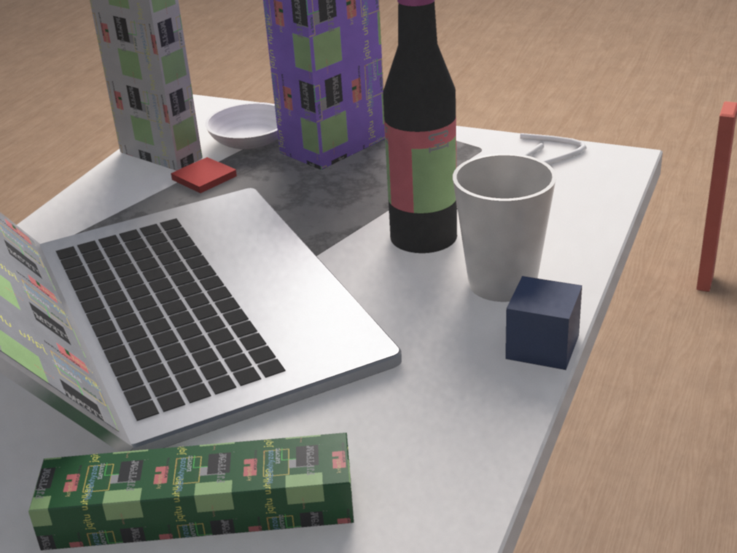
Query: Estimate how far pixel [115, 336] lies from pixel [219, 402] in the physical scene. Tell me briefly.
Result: My estimate is 4.9 inches.
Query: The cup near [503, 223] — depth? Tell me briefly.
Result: Maybe 31.2 inches.
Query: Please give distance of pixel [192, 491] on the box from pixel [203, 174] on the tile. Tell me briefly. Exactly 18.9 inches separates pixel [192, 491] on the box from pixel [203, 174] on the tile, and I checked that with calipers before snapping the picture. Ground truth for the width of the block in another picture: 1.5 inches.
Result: It's 18.9 inches, as stated.
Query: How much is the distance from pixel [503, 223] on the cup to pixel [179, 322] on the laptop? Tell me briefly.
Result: It comes to 10.3 inches.
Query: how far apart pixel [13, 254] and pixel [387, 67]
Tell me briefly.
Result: I get 121 inches.
